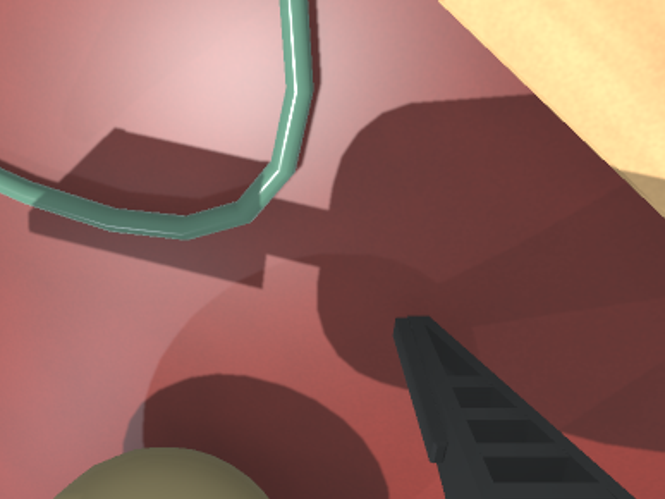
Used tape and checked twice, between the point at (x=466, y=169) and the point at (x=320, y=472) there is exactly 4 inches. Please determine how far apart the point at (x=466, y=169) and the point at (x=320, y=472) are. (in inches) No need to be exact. 4
